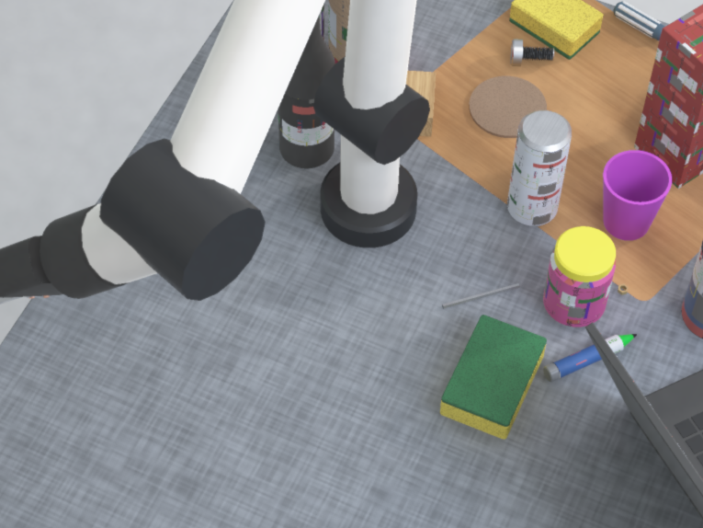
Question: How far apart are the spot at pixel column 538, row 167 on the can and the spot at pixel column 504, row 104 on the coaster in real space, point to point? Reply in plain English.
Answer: roughly 0.19 meters

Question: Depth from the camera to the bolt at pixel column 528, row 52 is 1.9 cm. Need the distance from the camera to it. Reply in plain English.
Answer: About 1.9 meters, going by the photo. Is 1.9 cm a typo?

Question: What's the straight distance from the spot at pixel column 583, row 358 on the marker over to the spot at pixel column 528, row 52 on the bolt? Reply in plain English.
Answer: Approximately 0.39 meters.

